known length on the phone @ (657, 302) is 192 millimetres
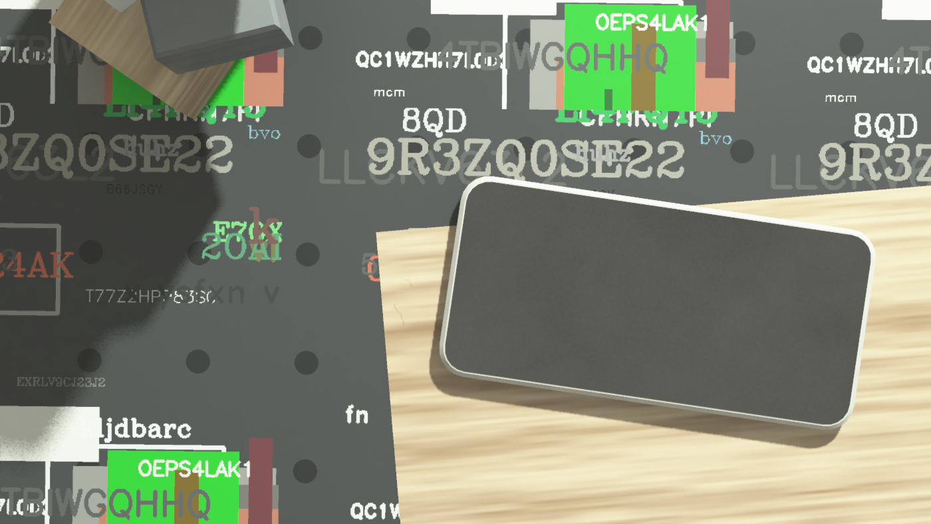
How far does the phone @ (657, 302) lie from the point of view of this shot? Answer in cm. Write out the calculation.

Actual size ~ 19.2 cm (given)
Edge pixels: (450, 272), (864, 333)
Size in the image = sqrt((864 - 450)**2 + (333 - 272)**2) = 418 px
Focal length ~ 1660 px
Depth = focal length * actual size / size in the image = 1660 * 19.2 / 418 = 76.2 cm
